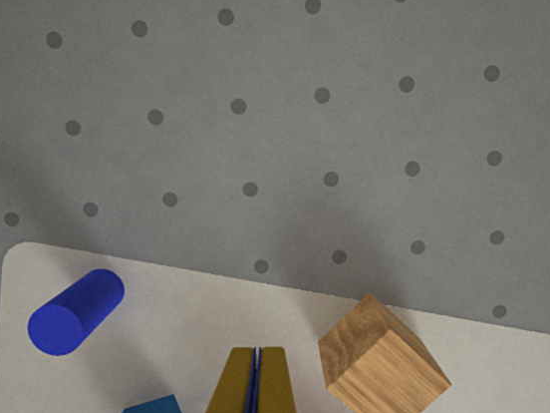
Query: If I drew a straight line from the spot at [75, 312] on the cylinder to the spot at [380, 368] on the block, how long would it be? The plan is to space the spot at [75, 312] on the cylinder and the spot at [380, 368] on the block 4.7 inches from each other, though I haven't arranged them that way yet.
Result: In the real scene, the spot at [75, 312] on the cylinder and the spot at [380, 368] on the block are separated by 6.1 inches, point to point.
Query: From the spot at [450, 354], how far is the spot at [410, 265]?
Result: The distance from the spot at [450, 354] to the spot at [410, 265] is 2.6 inches.
